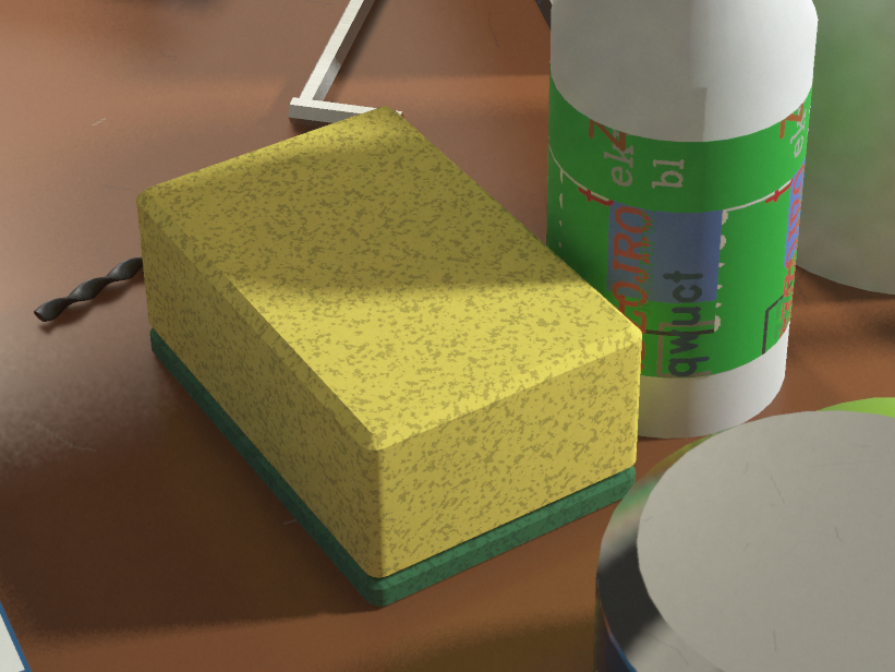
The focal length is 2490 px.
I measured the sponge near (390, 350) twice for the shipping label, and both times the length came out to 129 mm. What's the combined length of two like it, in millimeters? 258
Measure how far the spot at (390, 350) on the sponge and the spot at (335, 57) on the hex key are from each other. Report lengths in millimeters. 210
